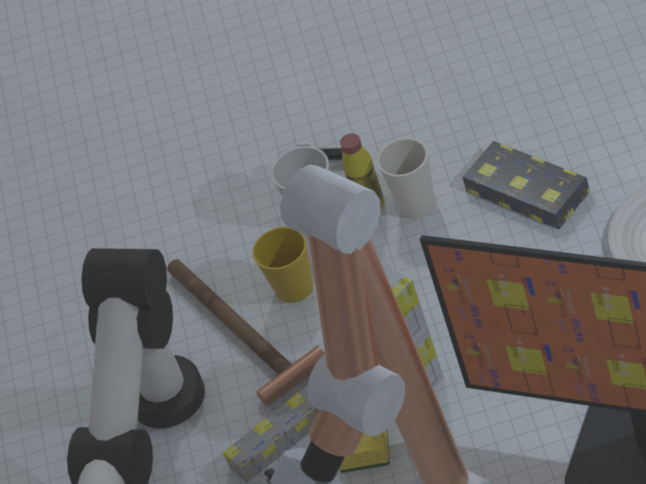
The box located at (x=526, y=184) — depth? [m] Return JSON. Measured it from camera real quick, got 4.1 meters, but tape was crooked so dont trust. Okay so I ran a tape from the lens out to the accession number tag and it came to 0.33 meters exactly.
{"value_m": 3.56}
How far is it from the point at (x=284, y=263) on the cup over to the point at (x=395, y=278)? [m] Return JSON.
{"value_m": 0.36}
